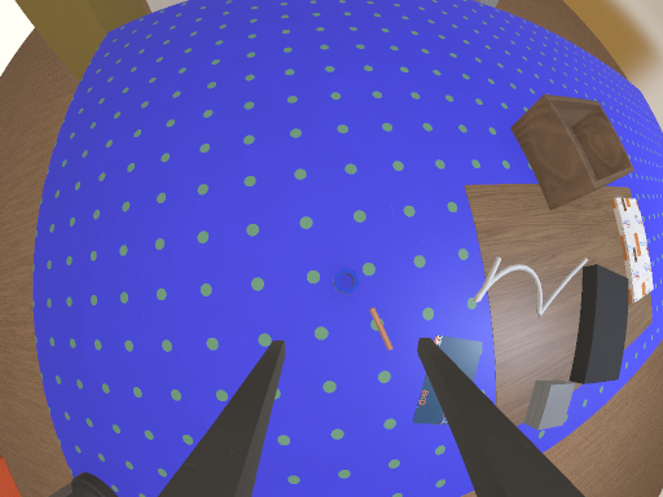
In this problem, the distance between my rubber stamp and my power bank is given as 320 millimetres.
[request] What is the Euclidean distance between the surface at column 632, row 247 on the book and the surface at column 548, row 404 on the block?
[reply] 330 millimetres
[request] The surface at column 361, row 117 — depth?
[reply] 262 millimetres
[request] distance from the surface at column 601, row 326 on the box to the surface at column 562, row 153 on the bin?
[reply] 216 millimetres
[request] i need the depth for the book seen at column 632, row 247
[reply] 251 millimetres
